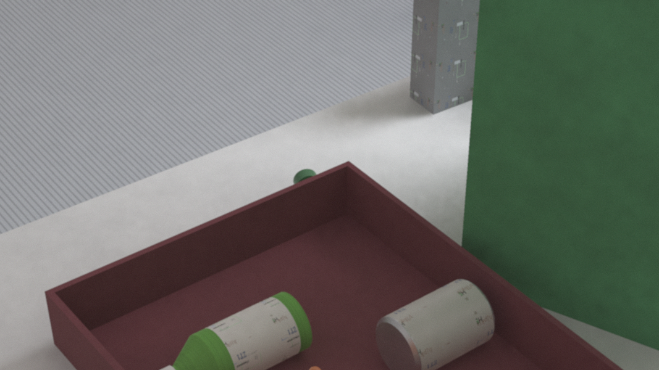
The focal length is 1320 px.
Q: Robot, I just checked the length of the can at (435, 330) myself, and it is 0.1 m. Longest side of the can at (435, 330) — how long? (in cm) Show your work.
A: Real size = 10.0 cm, as given
No estimate is needed, so the answer is 10.0 cm.
